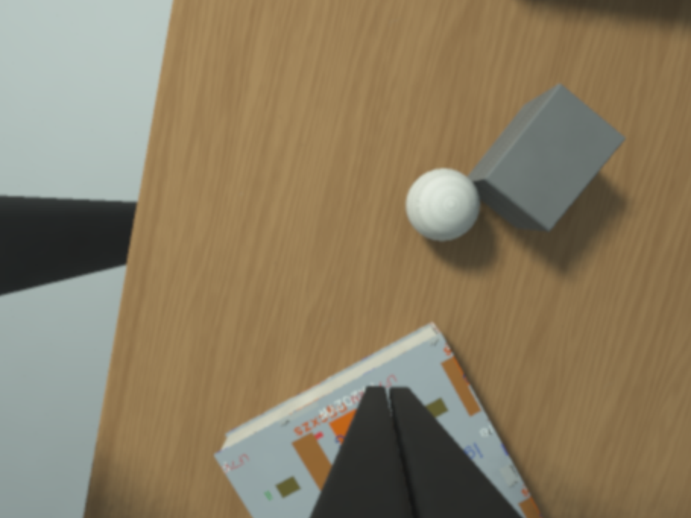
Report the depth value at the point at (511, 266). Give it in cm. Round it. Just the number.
26
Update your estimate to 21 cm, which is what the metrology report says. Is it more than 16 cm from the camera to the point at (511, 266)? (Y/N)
Y
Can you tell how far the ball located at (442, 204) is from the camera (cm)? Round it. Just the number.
17
